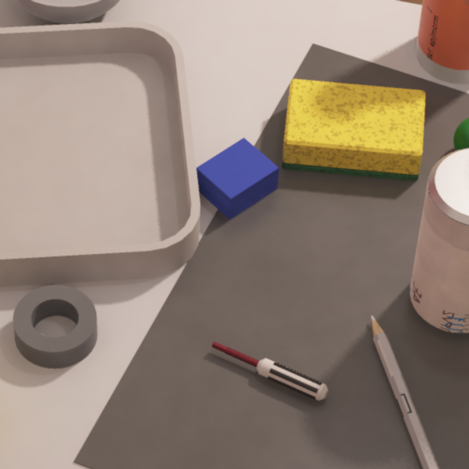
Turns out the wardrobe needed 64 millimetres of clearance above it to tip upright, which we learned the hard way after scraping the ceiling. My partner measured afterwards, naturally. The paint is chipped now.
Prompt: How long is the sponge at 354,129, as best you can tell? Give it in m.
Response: 0.1 metres.

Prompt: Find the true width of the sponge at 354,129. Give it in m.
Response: 0.07 metres.

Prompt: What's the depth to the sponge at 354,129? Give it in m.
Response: 1.37 metres.

